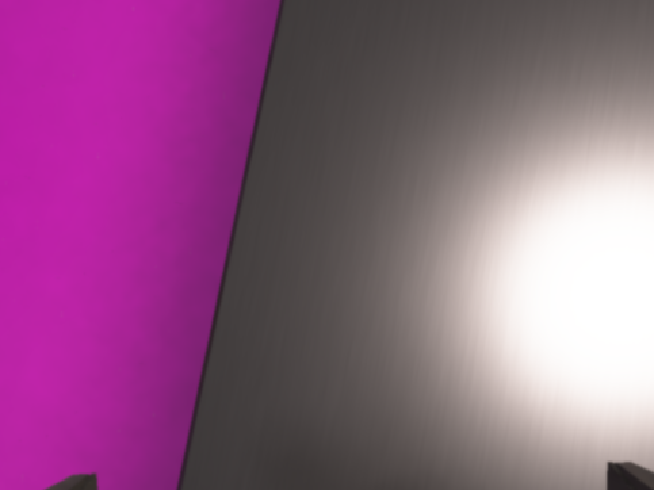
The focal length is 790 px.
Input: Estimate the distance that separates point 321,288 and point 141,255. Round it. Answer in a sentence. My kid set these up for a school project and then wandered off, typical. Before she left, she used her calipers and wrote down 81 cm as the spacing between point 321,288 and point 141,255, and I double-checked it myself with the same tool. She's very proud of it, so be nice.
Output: The answer is 81 cm.
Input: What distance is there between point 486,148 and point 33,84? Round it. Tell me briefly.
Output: 96 cm
